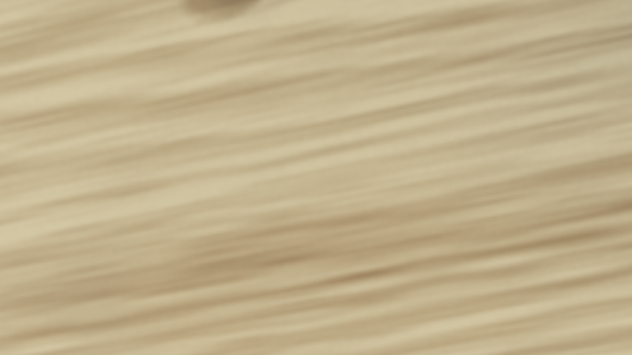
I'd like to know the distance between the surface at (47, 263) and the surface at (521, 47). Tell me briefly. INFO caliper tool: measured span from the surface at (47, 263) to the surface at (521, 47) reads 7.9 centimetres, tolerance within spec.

7.9 centimetres

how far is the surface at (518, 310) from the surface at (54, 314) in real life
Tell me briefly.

Straight line: 7.4 centimetres.

